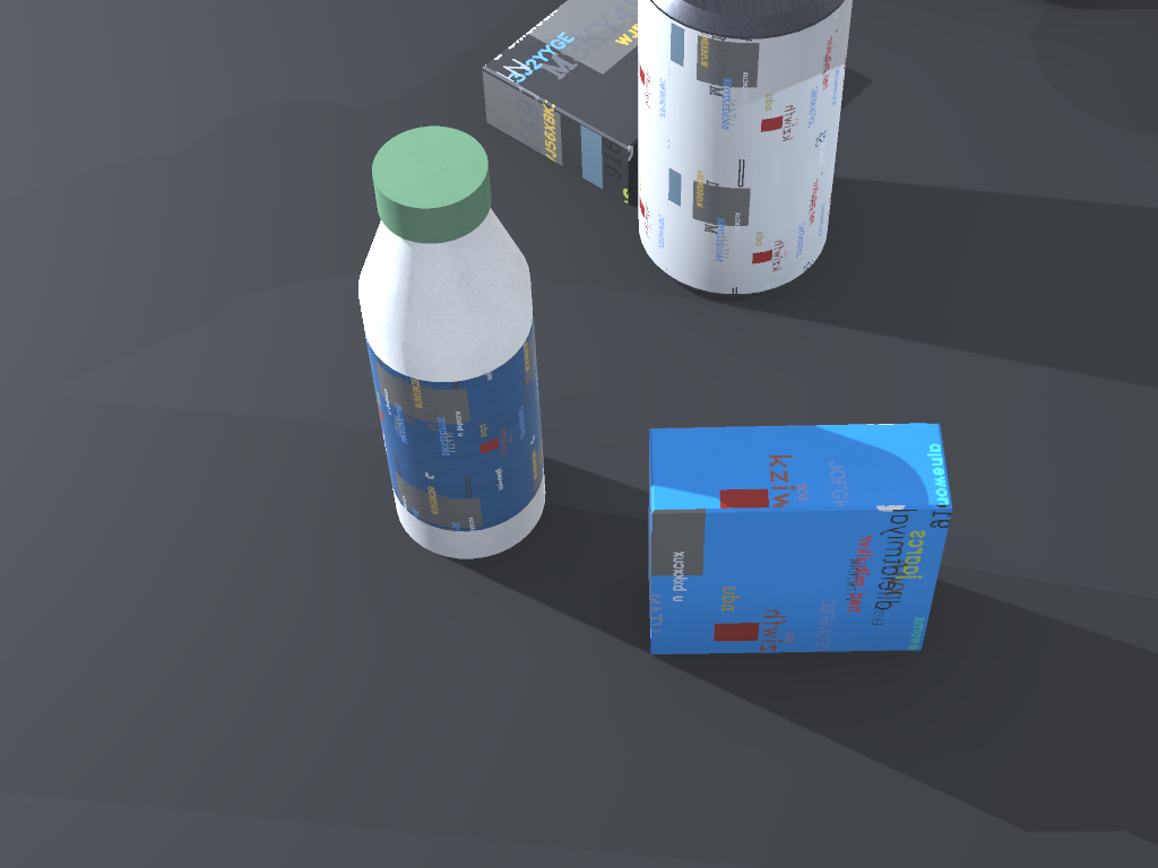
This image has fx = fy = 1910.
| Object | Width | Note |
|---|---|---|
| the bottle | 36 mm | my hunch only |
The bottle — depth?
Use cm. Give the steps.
Physical size ≈ 4.6 cm
Opposite edges: (368, 349), (534, 335)
Size in the image = √((534 - 368)² + (349 - 335)²) = 167 px
Distance from the camera = focal length · physical size / size in the image = 1910 · 4.6 / 167 = 52.6 cm
